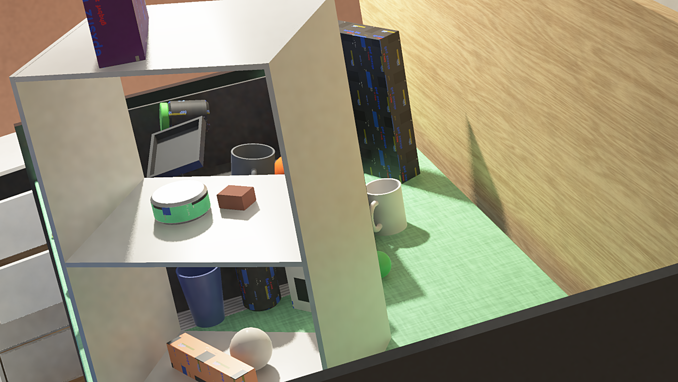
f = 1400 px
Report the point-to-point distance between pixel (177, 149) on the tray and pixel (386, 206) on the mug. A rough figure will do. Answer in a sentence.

The direct distance between pixel (177, 149) on the tray and pixel (386, 206) on the mug works out to 0.5 m.

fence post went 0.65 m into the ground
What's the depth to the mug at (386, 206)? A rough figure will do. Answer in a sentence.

The camera is separated from the mug at (386, 206) by 2.5 m.

